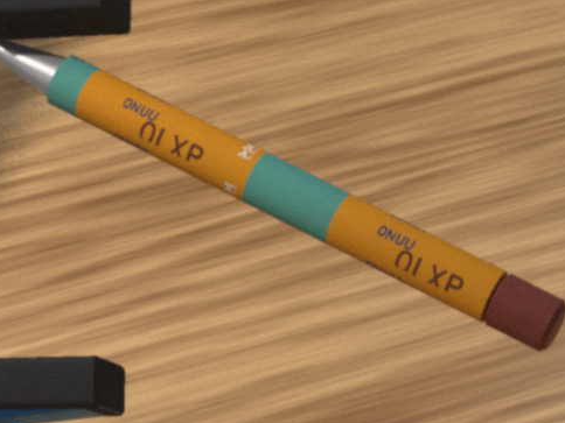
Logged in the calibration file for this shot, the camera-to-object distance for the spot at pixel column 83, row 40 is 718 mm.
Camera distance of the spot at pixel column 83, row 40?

718 mm

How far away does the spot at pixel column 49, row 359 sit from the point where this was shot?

422 mm

